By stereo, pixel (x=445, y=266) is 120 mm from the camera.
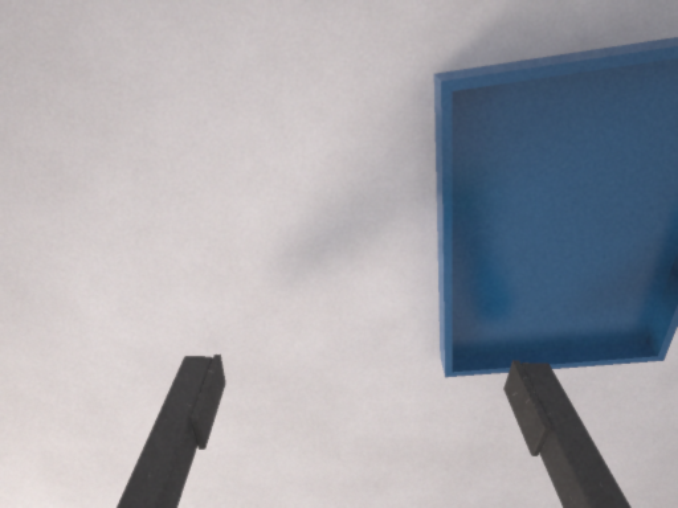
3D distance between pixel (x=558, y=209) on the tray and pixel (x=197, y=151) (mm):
102
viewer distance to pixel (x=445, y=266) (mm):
120
